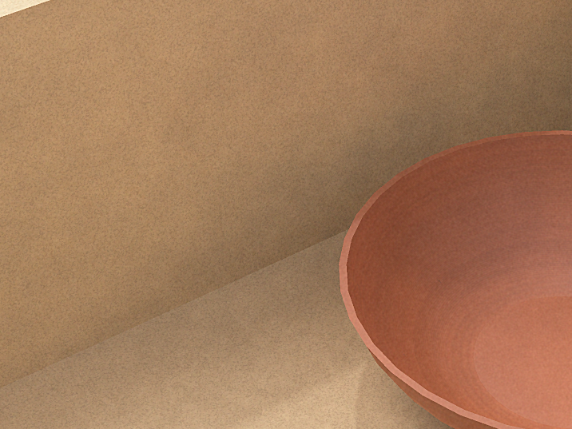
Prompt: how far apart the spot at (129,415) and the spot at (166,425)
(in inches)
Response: ~0.6 inches

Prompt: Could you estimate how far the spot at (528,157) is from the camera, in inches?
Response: It's roughly 26 inches from the lens.

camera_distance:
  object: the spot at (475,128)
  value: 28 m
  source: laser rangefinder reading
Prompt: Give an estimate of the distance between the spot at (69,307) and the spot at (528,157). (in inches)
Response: Looks like 8.2 inches.

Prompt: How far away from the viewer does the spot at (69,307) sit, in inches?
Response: Approximately 24.5 inches.

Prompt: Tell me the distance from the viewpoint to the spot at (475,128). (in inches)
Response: It looks closer to 28 inches, so I'd double-check that 28 m.

